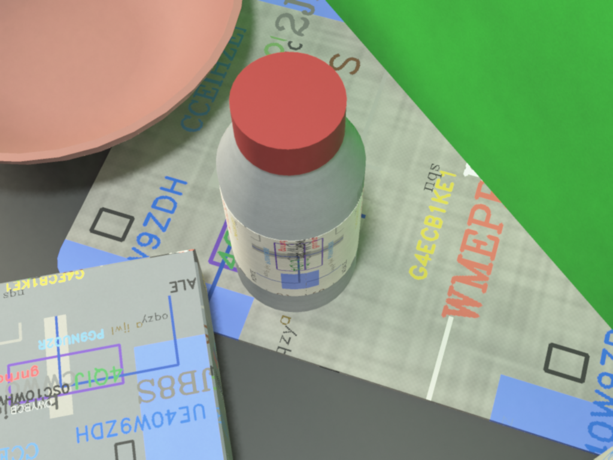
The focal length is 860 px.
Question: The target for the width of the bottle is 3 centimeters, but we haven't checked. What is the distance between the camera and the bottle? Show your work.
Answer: Real span ≈ 4.1 cm
Opposite edges: (217, 175), (363, 188)
Span in the image = √((363 - 217)² + (188 - 175)²) = 147 px
Distance from the camera = focal length × real span / span in the image = 860 × 4.1 / 147 = 24.0 cm
